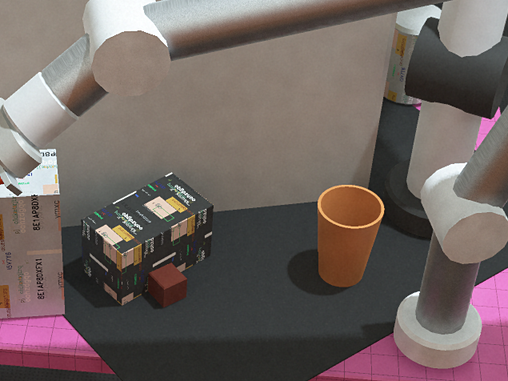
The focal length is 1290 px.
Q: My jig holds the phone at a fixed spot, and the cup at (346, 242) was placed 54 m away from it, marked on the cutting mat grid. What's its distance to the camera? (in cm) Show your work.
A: 54 m can't be right, so I'll go by the picture.
Actual size ≈ 5.8 cm
Opposite edges: (318, 236), (375, 236)
Size in pixels = 375 − 318 = 57 px
Distance = focal length × actual size ÷ size in pixels = 1290 × 5.8 ÷ 57 = 131.3 cm
